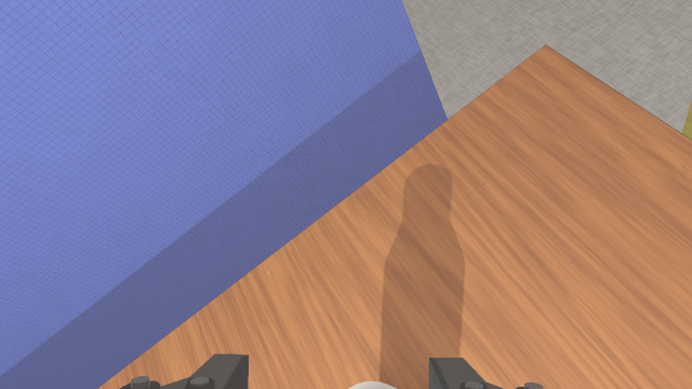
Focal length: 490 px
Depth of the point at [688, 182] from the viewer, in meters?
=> About 0.327 meters from the camera.
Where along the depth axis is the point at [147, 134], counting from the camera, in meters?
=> Roughly 0.663 meters from the viewpoint.
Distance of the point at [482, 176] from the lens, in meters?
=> 0.388 meters.
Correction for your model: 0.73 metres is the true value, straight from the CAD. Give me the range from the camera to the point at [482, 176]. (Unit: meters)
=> It's 0.73 meters away.
